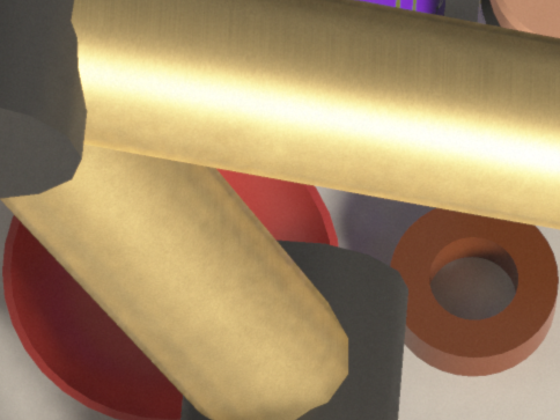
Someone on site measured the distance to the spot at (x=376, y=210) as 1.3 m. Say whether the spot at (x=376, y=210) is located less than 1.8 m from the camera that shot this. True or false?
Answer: true
